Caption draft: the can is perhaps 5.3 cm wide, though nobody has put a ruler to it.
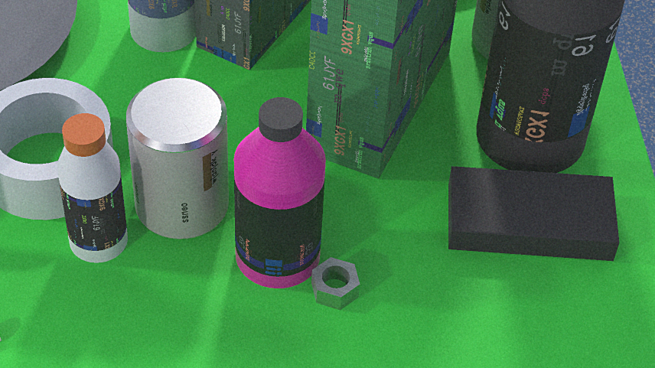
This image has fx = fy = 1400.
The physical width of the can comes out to 7.2 cm.
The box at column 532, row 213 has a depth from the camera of 105.8 cm.
